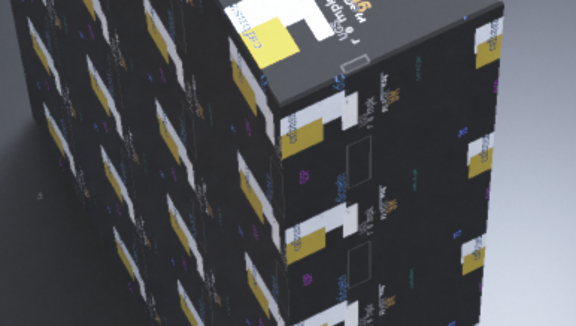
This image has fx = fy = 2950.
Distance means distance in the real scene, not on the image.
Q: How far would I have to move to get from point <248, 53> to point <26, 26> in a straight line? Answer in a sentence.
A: That's roughly 28 cm.
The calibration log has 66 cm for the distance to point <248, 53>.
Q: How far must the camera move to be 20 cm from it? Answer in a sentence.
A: It works out to 46 cm.
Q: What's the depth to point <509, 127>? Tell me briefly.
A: 99 cm from the camera.
